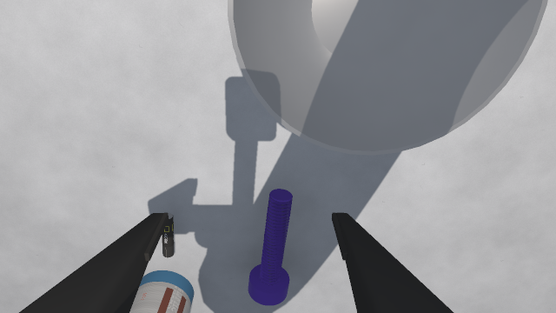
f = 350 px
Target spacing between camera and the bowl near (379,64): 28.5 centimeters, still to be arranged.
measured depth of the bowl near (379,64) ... 25.5 centimeters.
